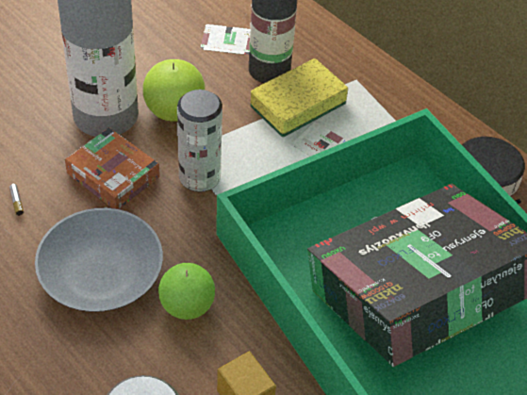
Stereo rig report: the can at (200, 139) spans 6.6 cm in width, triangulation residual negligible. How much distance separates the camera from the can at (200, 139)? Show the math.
Real size ≈ 6.6 cm, as given
Opposite edges: (178, 140), (221, 140)
Size in the image = 221 - 178 = 43 px
Focal length ≈ 1010 px
Depth = focal length × real size / size in the image = 1010 × 6.6 / 43 = 155.0 cm
